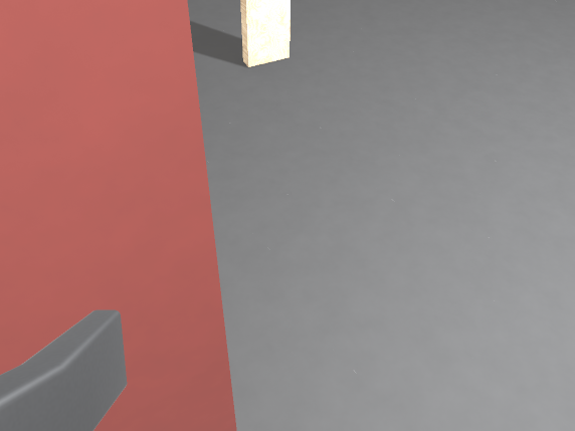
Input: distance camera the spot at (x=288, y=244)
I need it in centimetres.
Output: The spot at (x=288, y=244) is at a depth of 134.9 centimeters.
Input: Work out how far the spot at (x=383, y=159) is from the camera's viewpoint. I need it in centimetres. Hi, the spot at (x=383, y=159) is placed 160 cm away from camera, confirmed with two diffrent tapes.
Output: The range from the camera to the spot at (x=383, y=159) is 160 centimeters.
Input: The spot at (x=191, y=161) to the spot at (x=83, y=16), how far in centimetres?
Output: The Euclidean distance from the spot at (x=191, y=161) to the spot at (x=83, y=16) measures 14.3 centimeters.
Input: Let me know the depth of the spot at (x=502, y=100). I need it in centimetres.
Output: The camera sees the spot at (x=502, y=100) at a depth of 185.5 centimeters.
